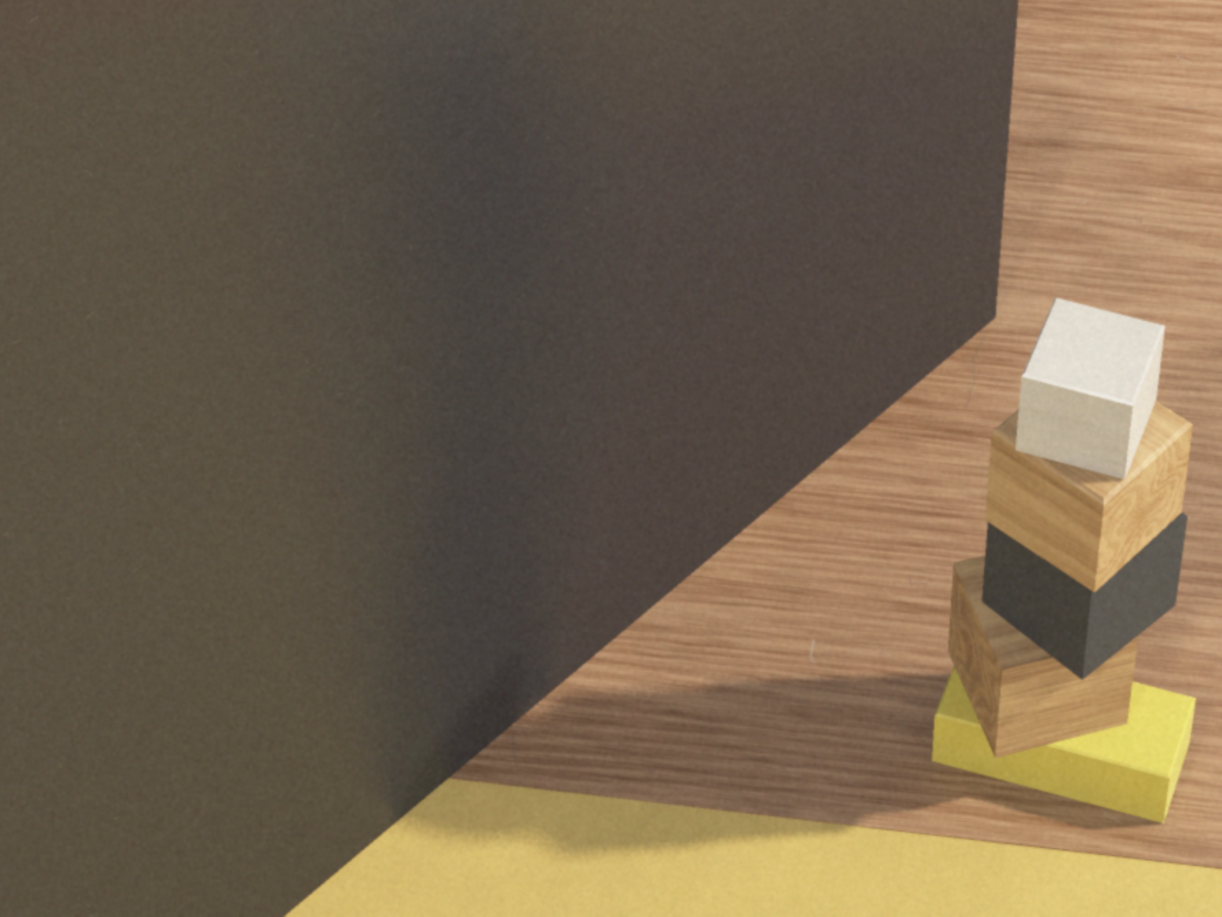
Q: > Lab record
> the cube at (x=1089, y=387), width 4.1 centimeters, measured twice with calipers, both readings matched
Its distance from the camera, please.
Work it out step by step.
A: Real span ≈ 4.1 cm (from the question)
Opposite edges: (1024, 370), (1152, 404)
Apparent span = √((1152 - 1024)² + (404 - 370)²) = 132 px
Focal length ≈ 3710 px
Distance = focal length × real span / apparent span = 3710 × 4.1 / 132 = 115.2 cm
